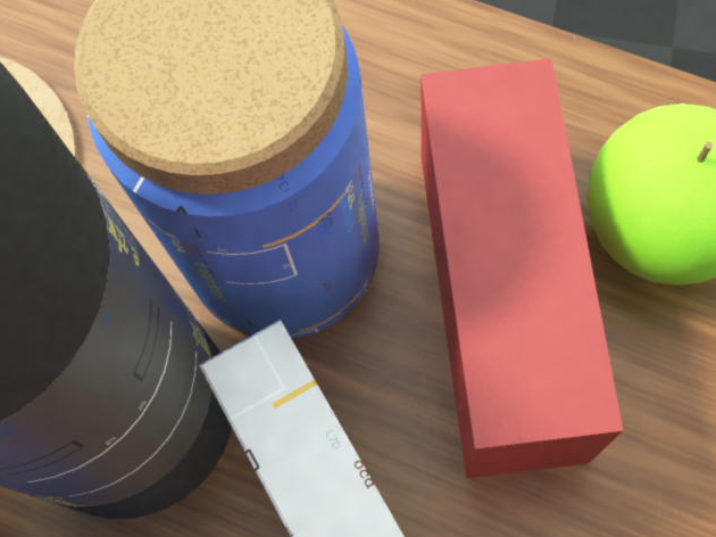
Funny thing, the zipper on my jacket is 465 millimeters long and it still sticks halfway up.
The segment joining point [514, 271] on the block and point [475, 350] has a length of 27 millimeters.
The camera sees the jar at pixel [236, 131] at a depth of 235 millimeters.
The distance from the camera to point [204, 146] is 234 millimeters.
